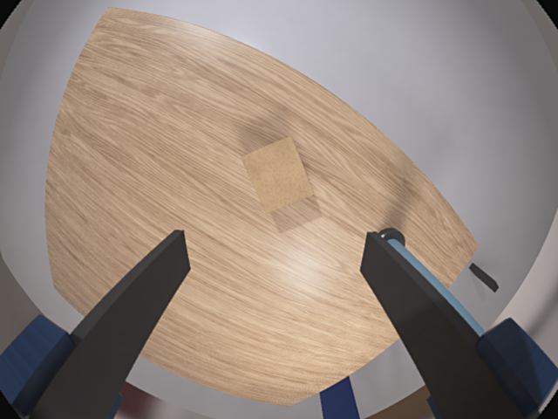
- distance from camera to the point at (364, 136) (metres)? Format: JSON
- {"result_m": 0.36}
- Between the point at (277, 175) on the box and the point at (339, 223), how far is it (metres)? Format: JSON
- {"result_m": 0.172}
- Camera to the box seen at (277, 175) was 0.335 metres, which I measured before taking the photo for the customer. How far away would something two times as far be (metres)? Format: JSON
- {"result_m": 0.67}
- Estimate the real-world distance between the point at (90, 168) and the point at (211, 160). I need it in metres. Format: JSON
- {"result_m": 0.35}
